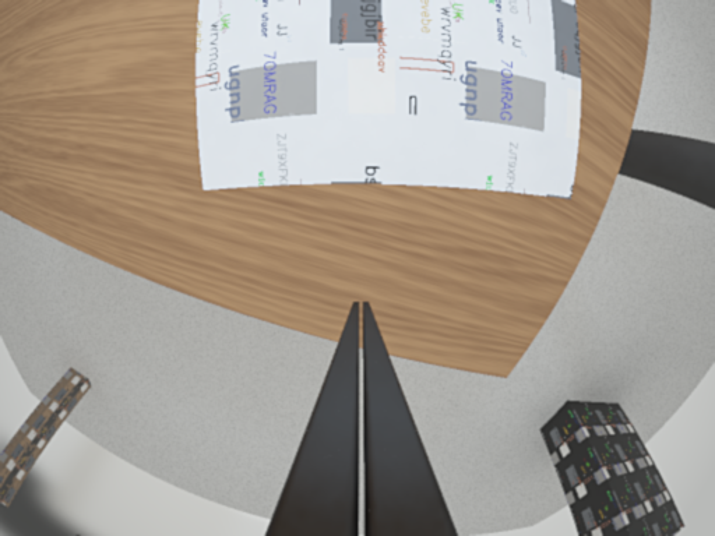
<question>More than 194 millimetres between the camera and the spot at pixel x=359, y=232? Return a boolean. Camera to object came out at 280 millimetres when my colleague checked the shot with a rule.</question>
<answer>true</answer>
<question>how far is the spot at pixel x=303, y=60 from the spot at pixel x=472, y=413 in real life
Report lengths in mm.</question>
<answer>2480 millimetres</answer>
